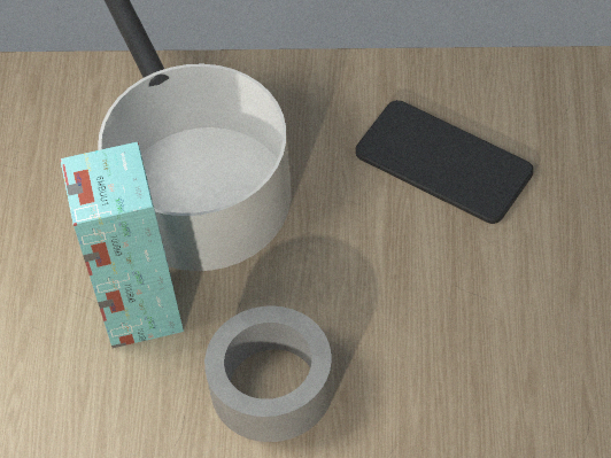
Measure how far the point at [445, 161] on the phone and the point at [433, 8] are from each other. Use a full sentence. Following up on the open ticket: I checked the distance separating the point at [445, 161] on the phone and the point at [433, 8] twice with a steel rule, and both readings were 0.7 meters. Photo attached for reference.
The straight-line distance between the point at [445, 161] on the phone and the point at [433, 8] is 0.7 meters.

